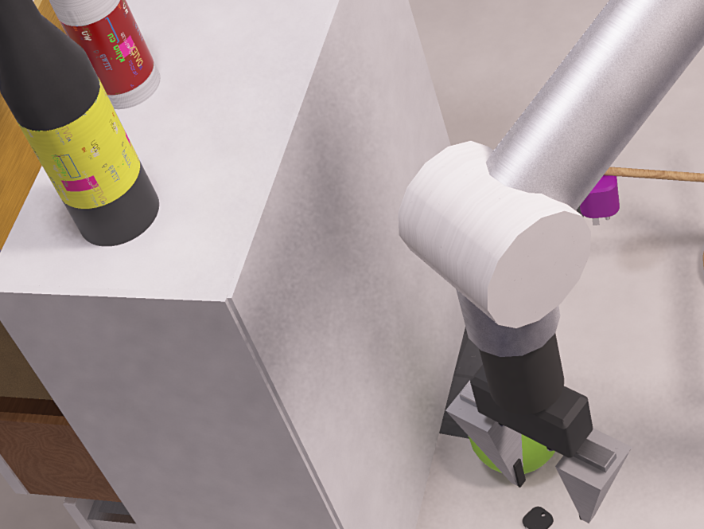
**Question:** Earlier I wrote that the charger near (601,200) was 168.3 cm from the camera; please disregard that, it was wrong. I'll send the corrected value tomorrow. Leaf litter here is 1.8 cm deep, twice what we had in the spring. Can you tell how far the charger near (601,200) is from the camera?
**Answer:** I'd estimate 143.3 cm.

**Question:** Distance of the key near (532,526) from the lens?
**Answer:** It's 139.8 cm away.

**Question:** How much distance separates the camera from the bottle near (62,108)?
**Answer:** Depth: 100.2 cm.

